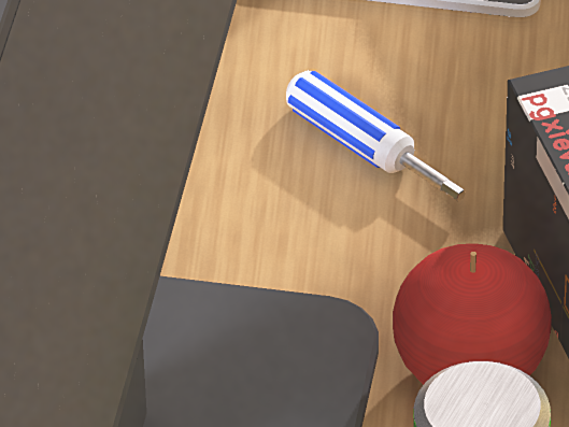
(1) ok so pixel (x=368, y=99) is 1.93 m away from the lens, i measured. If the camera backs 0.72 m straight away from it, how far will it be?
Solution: 2.65 m
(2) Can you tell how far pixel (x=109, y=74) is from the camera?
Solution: ~1.55 m
